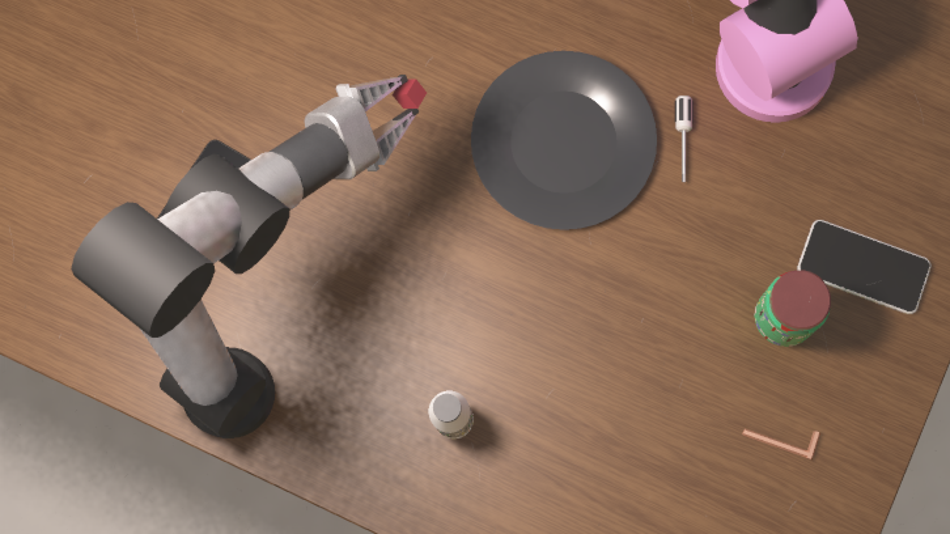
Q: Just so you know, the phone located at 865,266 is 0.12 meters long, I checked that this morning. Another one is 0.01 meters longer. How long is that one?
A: 0.13 meters.
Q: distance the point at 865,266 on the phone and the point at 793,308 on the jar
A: 0.14 meters.
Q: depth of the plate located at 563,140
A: 1.47 meters.
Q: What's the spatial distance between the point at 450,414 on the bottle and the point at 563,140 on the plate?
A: 0.31 meters.
